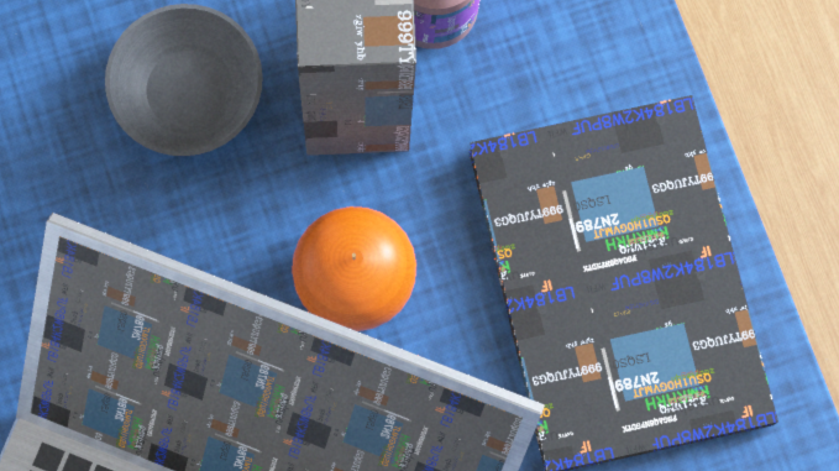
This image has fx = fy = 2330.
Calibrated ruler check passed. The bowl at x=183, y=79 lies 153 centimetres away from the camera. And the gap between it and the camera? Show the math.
Distance from the camera ~ 153.0 cm (from the question)
No estimate is needed, so the answer is 153.0 cm.
